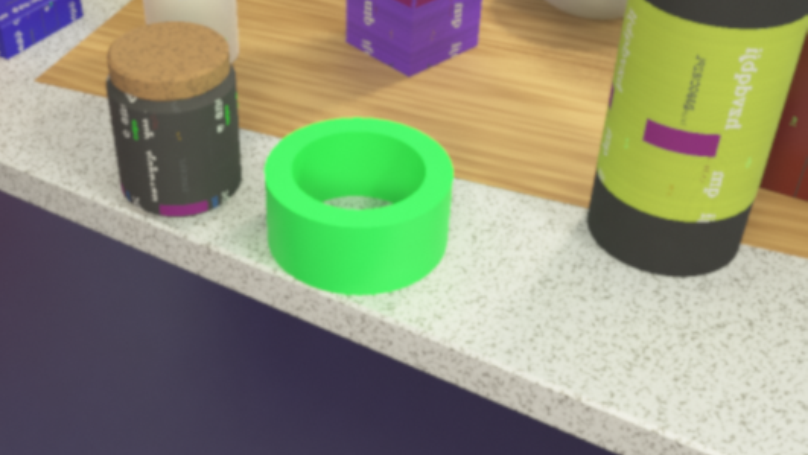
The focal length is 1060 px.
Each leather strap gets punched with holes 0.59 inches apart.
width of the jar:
2.9 inches
